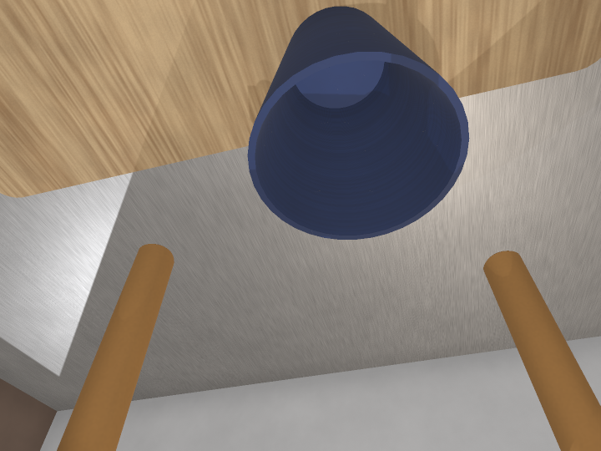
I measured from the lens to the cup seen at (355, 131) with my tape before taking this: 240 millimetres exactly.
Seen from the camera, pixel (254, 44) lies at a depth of 235 millimetres.
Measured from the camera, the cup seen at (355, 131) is 240 millimetres away.
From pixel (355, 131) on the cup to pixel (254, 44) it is 79 millimetres.
